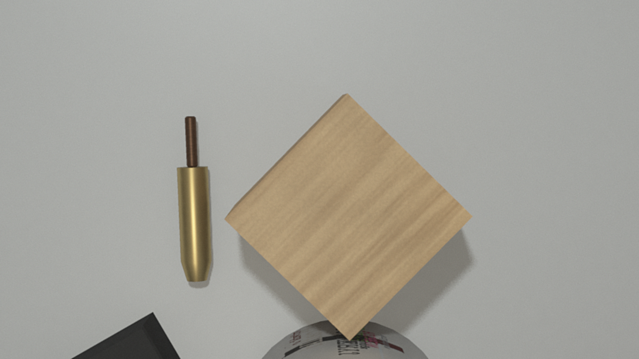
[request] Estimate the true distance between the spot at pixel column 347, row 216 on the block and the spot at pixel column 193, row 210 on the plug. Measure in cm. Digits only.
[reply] 6.8
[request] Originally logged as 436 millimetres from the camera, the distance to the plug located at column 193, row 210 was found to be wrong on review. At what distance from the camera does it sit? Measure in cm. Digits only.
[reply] 41.1
